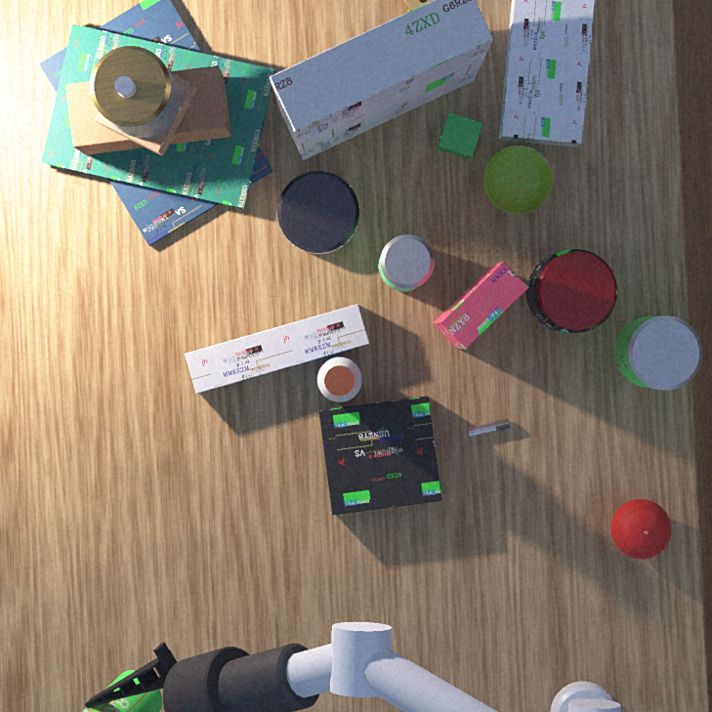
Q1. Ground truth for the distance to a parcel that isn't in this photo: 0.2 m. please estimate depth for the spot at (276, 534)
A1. The camera is 2.01 m from the spot at (276, 534).

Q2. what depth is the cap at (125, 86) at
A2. Around 1.71 m.

